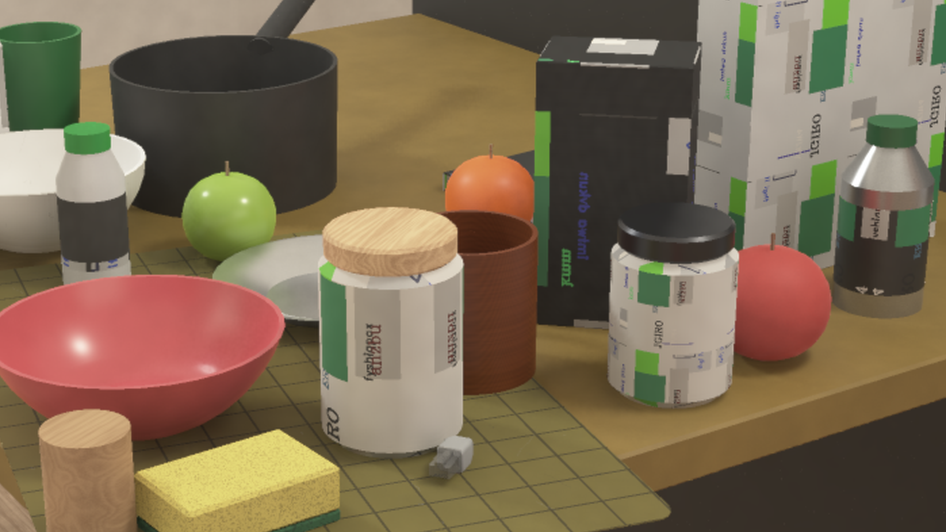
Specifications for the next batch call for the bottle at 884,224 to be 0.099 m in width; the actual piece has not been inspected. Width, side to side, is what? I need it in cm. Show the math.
Distance: about 121.9 cm
Opposite edges: (837, 211), (930, 220)
Span in pixels = sqrt((930 - 837)^2 + (220 - 211)^2) = 93 px
Focal length: about 1980 px
True span = distance * span in pixels / focal length = 121.9 * 93 / 1980 = 5.7 cm
